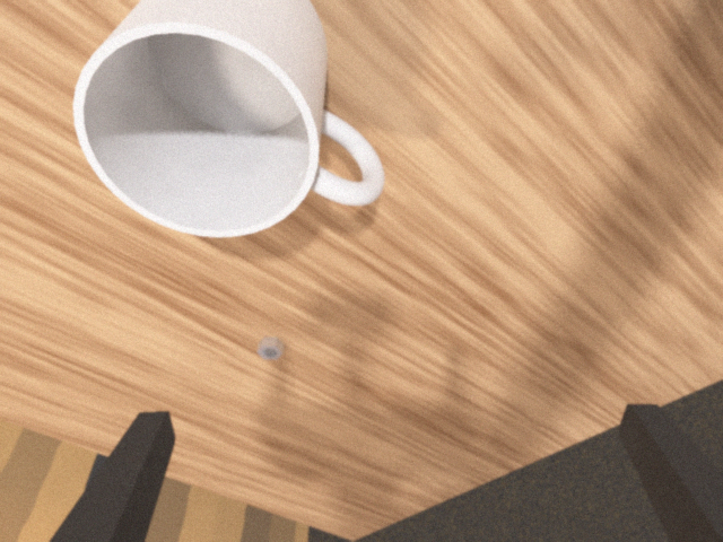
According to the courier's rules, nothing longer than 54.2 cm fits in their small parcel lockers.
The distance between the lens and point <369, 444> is 49.9 cm.
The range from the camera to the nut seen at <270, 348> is 38.9 cm.
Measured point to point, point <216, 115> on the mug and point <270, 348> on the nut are 17.8 cm apart.
